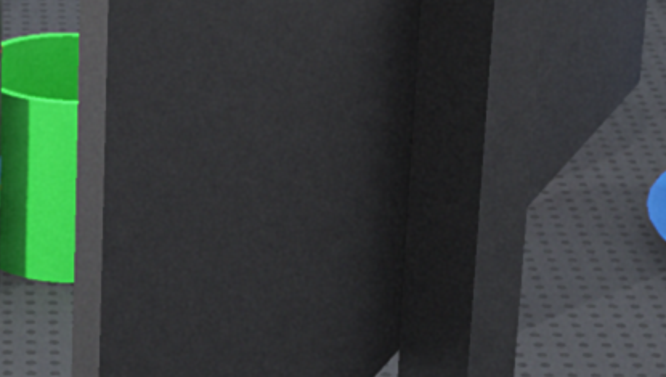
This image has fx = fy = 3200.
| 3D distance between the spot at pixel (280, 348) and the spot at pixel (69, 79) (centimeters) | 54.5 |
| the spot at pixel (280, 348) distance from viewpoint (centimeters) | 98.2 |
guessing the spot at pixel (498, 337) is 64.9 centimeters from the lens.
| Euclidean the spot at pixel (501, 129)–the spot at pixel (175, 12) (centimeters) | 24.1 |
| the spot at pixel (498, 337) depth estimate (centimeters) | 111.5 |
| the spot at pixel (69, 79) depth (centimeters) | 150.7 |
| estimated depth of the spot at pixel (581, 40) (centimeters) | 124.9 |
